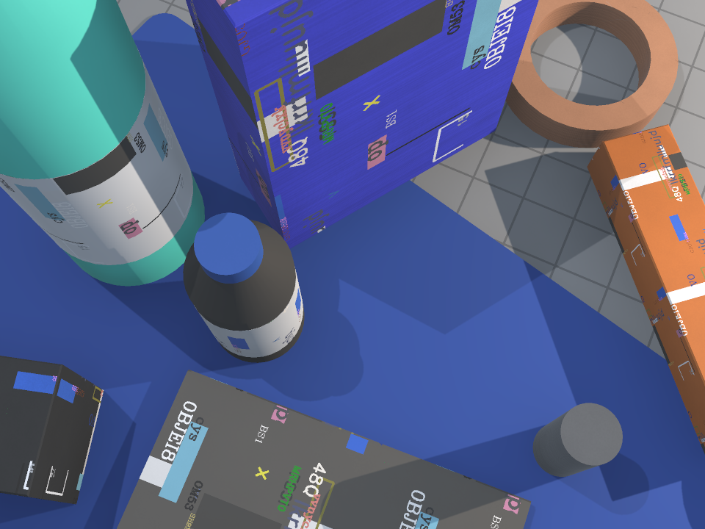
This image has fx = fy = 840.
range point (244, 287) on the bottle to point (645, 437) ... 24.8 centimeters
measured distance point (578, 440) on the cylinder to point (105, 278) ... 28.2 centimeters
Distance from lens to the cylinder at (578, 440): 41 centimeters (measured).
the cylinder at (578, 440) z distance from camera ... 41 centimeters
